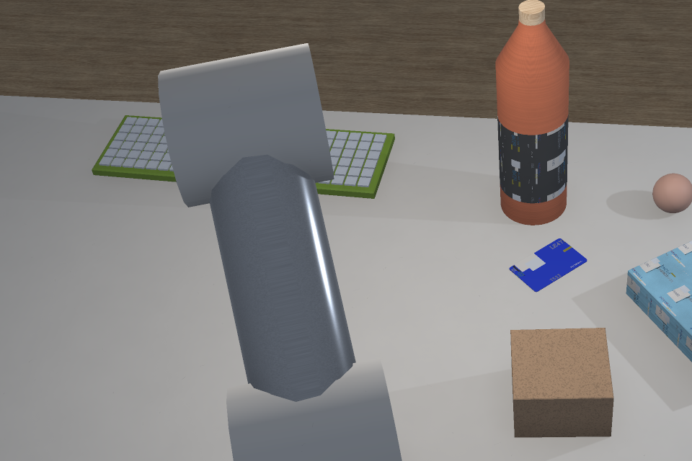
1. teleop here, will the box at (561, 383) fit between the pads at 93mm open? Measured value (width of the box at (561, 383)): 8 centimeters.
yes
